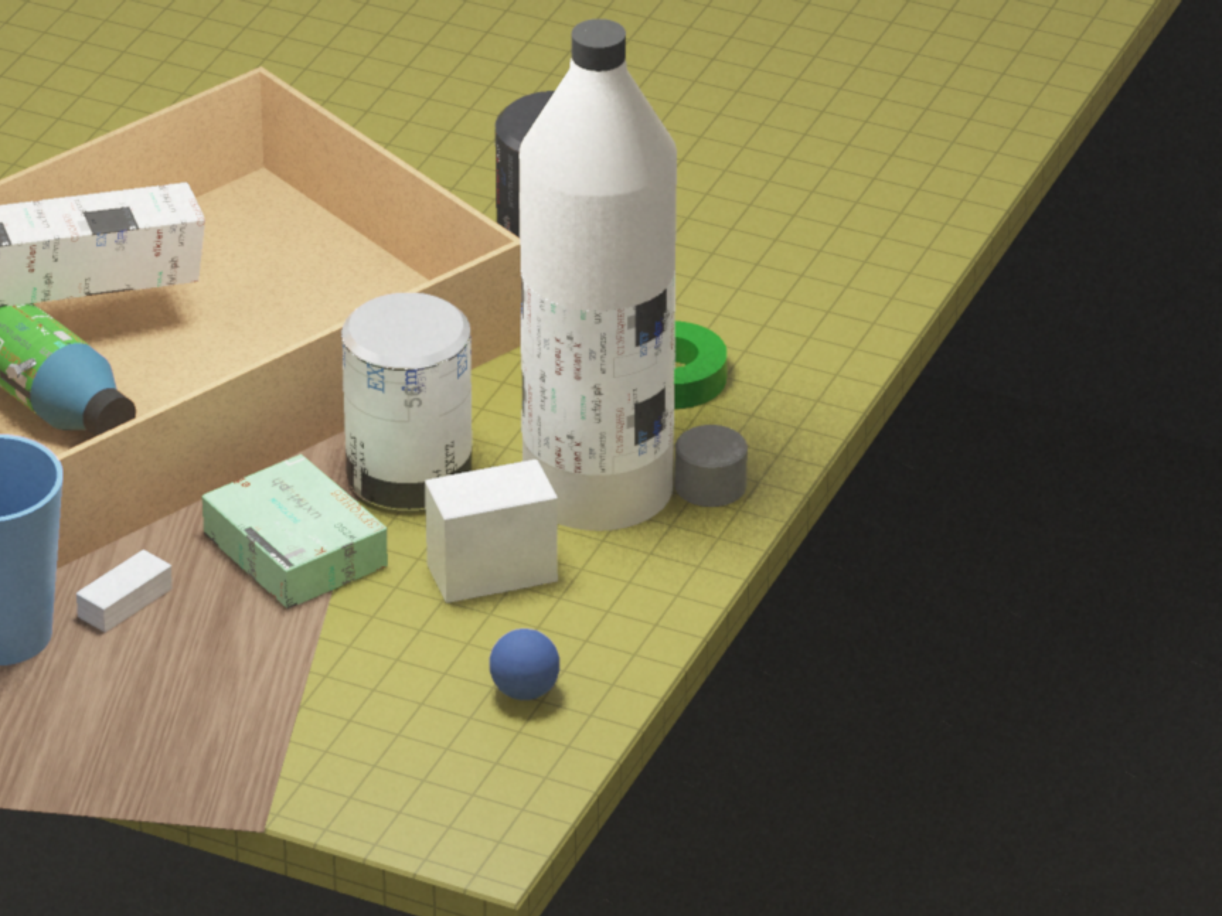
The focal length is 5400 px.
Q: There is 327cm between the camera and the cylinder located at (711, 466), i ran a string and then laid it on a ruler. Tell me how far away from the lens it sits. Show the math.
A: Distance from the camera ≈ 327.0 cm (from the question)
No estimate is needed, so the answer is 327.0 cm.
